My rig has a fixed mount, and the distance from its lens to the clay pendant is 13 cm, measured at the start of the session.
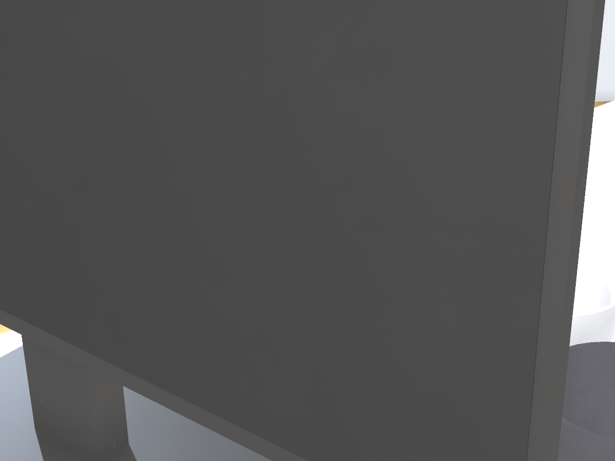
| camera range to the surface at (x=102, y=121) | 54.7 cm. |
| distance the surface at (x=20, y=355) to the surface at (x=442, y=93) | 45.5 cm. |
